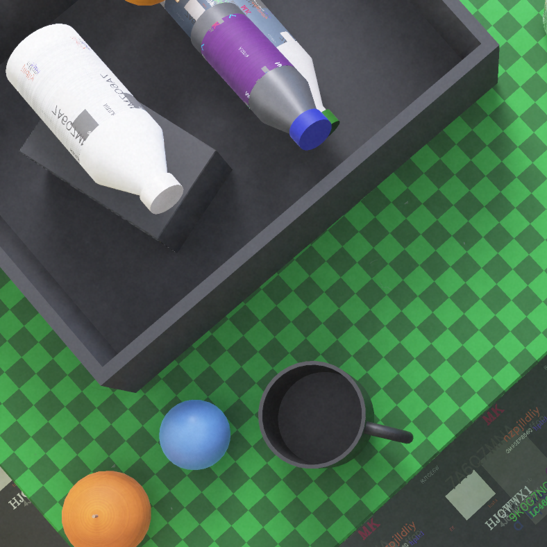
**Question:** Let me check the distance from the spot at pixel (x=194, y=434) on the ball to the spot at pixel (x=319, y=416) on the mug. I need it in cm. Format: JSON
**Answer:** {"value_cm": 10.8}

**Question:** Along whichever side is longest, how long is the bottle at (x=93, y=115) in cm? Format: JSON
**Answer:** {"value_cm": 17.1}

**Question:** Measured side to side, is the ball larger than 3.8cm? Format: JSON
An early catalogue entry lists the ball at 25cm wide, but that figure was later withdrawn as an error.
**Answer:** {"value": true}

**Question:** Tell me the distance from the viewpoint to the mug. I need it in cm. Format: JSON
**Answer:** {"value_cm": 127.5}

